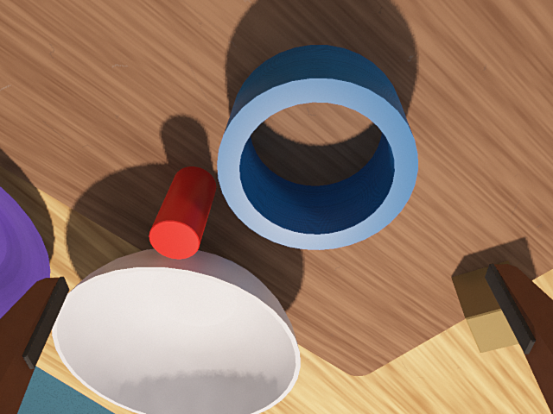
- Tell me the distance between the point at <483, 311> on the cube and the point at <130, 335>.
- 255 mm.
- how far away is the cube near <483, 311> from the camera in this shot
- 294 mm.
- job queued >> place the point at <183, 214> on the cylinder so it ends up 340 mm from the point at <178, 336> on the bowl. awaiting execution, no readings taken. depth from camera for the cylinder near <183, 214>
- 248 mm.
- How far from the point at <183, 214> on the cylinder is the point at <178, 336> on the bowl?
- 164 mm.
